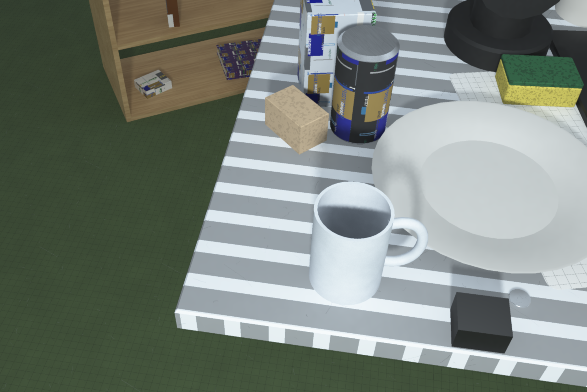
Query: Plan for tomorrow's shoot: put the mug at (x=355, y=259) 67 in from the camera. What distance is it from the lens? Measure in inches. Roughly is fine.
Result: 22 in.
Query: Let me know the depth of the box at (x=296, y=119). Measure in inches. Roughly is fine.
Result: 28 in.
